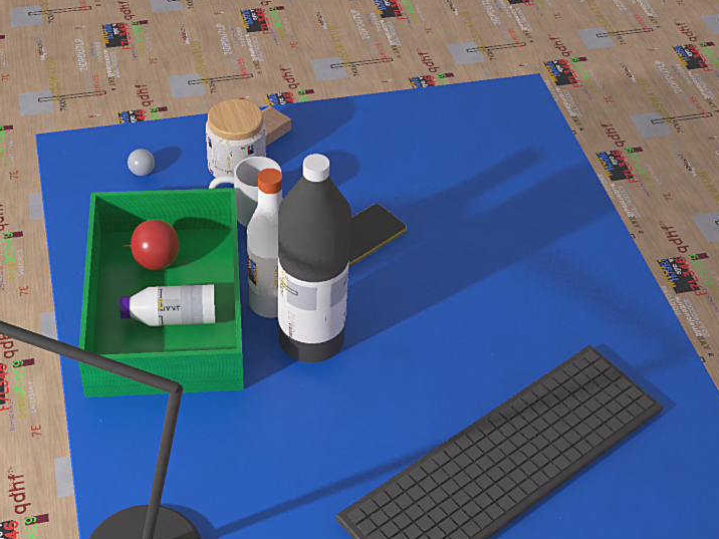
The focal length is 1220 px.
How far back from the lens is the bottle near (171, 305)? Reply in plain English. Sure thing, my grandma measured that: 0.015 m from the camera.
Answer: Roughly 1.6 m. The 0.015 m figure must have the wrong number or unit.
